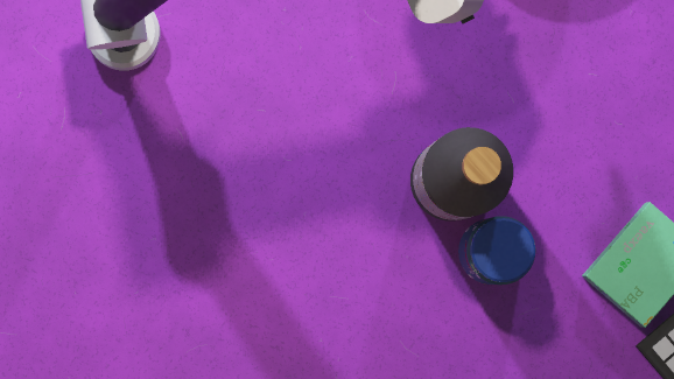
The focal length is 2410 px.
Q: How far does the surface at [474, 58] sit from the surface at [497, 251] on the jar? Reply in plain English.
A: It's about 21 cm.
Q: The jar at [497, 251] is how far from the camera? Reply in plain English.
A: I'd say 214 cm.
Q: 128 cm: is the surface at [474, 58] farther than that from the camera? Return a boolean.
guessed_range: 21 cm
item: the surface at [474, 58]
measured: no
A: True
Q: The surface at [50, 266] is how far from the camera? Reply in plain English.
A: I'd estimate 224 cm.
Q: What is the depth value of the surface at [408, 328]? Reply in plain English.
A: About 225 cm.
